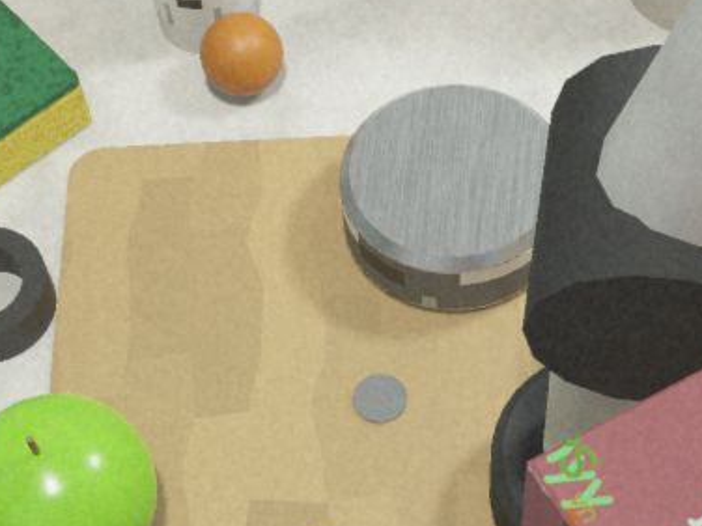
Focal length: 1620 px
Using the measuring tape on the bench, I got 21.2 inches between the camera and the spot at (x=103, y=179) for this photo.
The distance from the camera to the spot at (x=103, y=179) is 21.2 inches.
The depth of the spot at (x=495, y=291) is 19.5 inches.
